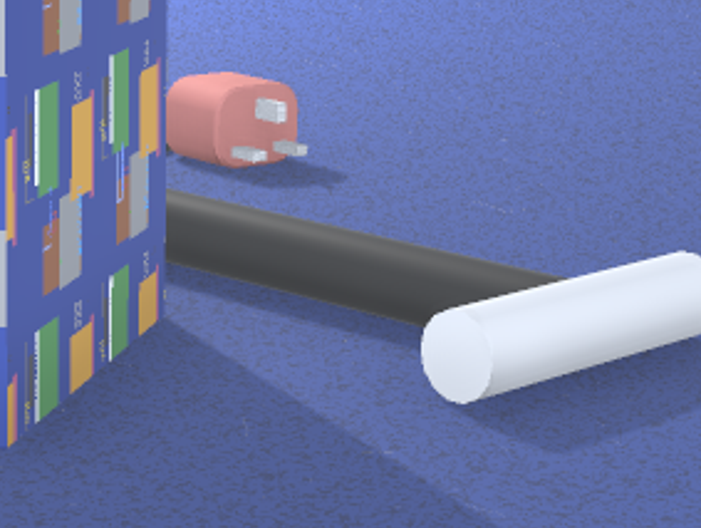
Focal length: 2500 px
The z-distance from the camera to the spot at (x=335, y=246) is 79.5 cm.
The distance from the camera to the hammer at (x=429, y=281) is 76.5 cm.
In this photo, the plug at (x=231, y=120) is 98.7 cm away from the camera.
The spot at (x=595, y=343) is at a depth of 70.1 cm.
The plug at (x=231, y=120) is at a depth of 98.7 cm.
